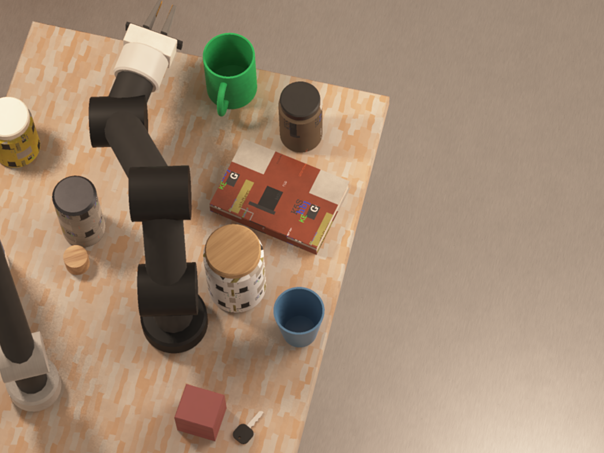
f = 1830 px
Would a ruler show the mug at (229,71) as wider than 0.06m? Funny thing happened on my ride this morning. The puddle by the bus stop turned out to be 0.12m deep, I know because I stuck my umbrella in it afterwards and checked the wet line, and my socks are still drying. Yep.
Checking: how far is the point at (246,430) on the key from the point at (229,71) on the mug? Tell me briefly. 0.6m
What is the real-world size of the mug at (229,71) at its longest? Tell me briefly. Around 0.12m long.
